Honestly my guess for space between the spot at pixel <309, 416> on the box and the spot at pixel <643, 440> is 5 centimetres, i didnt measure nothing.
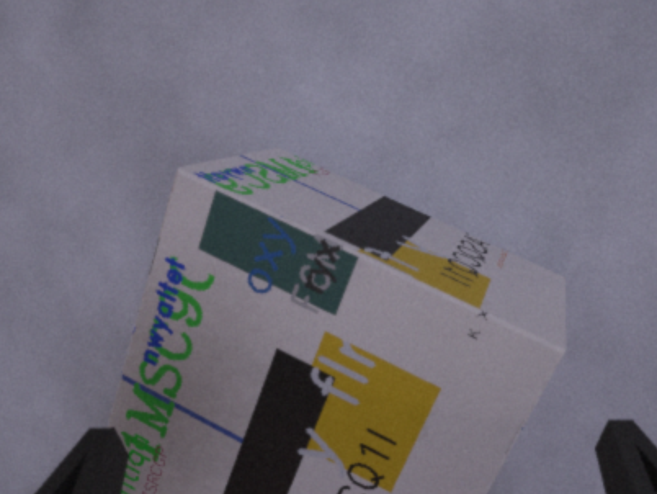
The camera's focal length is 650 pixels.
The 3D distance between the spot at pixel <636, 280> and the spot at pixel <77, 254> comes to 17 centimetres.
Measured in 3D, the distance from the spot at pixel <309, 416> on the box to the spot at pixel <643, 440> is 7 centimetres.
